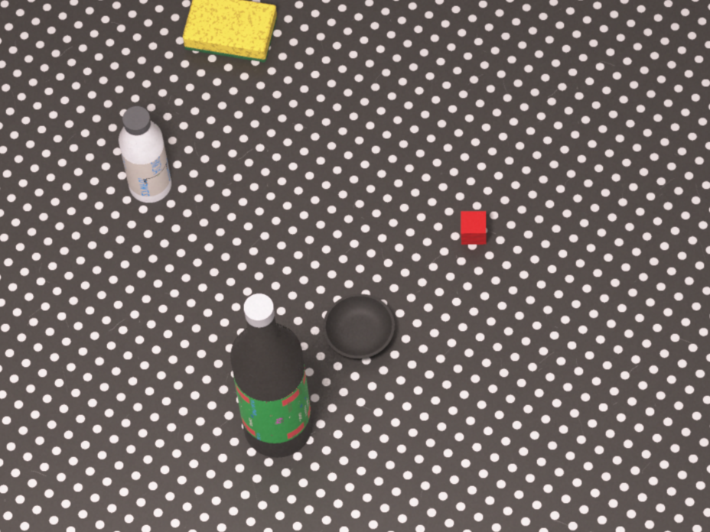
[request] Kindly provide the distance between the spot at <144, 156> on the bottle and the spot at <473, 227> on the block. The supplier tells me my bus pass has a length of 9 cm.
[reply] roughly 38 cm
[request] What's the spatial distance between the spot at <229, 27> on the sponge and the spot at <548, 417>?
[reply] roughly 61 cm
